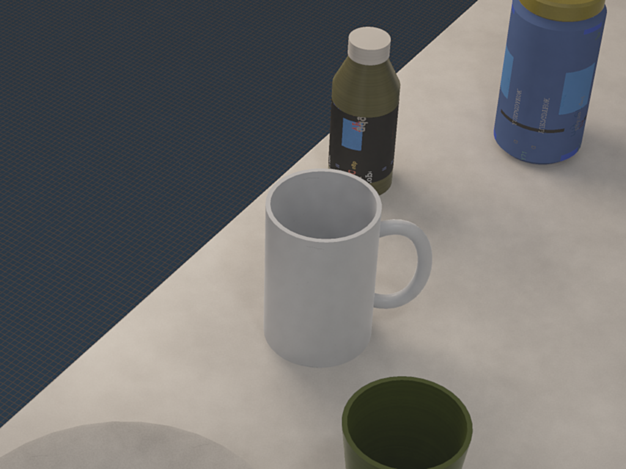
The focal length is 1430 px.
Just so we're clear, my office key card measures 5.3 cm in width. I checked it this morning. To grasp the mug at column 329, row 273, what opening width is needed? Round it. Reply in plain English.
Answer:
Around 11 cm, I'd say.
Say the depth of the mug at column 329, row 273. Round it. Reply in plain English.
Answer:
Maybe 90 cm.
